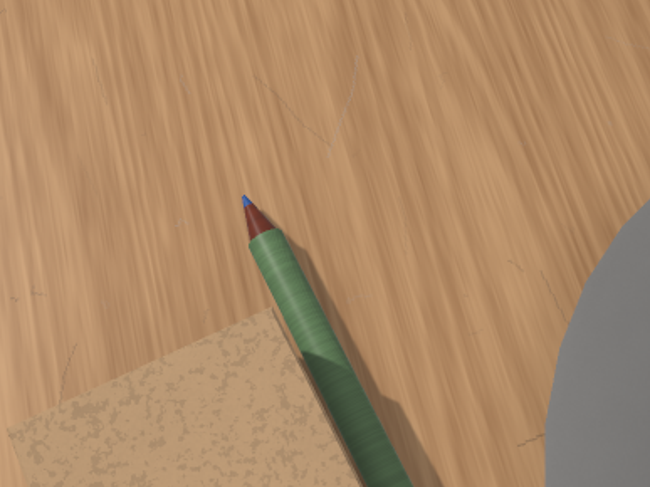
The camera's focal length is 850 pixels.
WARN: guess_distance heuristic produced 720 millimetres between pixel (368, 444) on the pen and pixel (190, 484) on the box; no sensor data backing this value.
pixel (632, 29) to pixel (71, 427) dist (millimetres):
214
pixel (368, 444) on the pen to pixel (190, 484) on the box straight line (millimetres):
50
